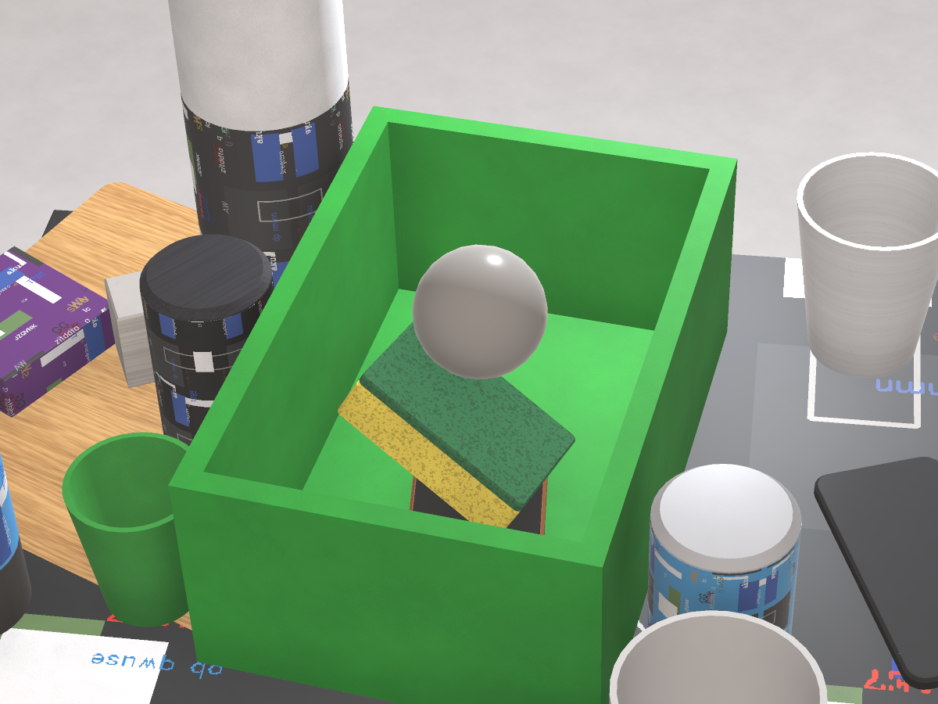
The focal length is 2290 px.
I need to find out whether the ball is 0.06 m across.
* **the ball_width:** 0.07 m.
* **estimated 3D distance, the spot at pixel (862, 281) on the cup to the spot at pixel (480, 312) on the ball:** 0.22 m.
